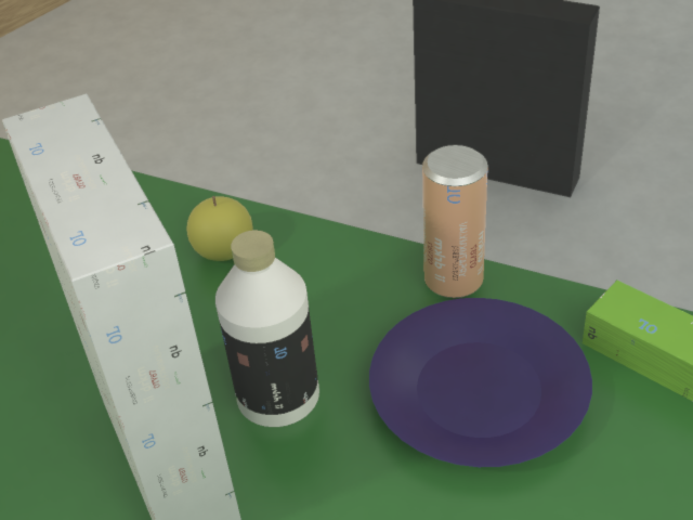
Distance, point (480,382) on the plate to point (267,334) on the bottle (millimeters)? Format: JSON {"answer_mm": 192}
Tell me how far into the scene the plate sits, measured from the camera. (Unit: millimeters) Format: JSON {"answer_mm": 800}
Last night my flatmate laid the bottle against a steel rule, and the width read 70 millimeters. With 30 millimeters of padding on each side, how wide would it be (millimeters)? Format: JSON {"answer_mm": 130}
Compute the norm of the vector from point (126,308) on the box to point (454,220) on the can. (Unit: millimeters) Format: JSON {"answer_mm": 372}
